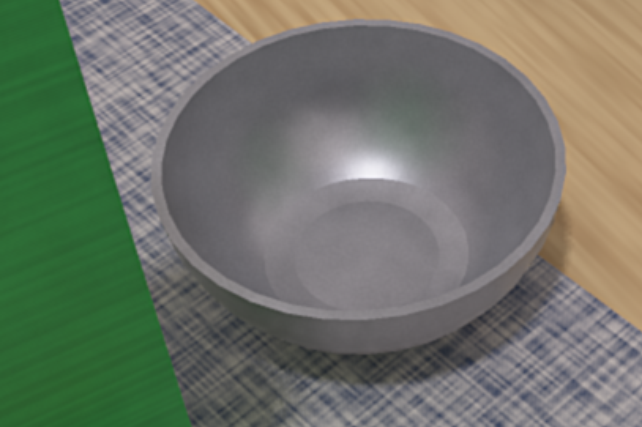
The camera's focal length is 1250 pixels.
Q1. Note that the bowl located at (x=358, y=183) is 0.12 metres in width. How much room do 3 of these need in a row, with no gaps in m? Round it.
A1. 0.36 metres

